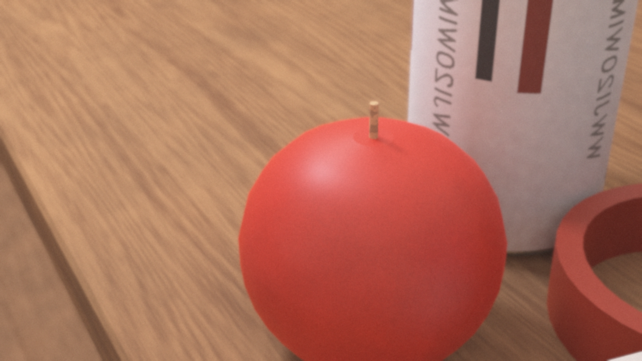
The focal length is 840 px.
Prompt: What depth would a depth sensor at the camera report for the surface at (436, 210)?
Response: Roughly 21.5cm.

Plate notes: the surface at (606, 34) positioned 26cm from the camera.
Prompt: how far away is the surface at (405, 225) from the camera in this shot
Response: Roughly 21cm.

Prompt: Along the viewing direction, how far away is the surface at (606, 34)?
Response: 26cm.

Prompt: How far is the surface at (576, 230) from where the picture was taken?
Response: Roughly 27.2cm.

